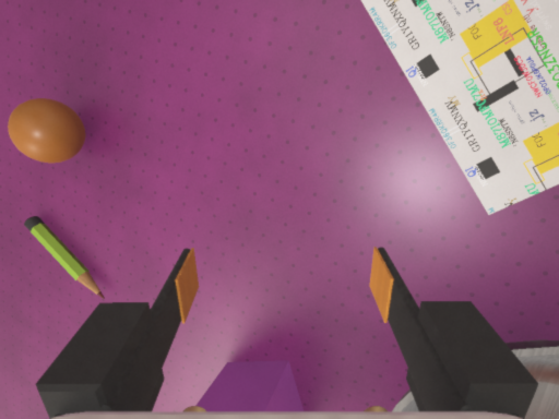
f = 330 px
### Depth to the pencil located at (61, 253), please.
The pencil located at (61, 253) sits about 0.25 m away.

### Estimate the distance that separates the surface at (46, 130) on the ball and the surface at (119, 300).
Straight line: 0.13 m.

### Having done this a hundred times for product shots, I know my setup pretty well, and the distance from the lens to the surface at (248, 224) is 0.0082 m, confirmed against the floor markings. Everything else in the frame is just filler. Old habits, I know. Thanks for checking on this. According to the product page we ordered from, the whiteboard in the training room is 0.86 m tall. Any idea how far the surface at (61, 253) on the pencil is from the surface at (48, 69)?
It's about 0.13 m.

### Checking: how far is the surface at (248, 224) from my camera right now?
0.0082 m can't be right. It looks like about 0.2 m.

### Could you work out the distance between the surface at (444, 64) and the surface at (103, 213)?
Just about 0.23 m.

